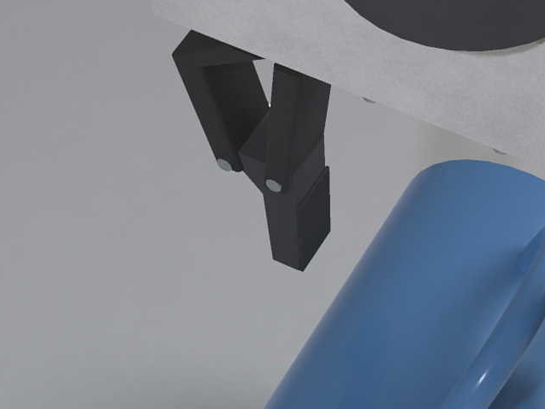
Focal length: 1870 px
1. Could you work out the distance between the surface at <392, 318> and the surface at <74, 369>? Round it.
19 centimetres
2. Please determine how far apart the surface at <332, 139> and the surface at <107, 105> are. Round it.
10 centimetres
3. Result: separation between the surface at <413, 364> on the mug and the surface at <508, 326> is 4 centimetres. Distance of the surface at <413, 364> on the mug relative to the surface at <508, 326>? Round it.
4 centimetres
